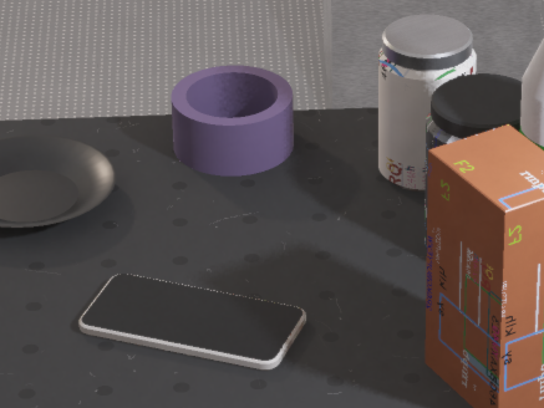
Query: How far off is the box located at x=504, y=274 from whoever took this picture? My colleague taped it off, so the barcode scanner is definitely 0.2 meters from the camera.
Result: 1.7 meters, roughly.
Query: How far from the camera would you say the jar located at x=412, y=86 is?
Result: Approximately 2 meters.
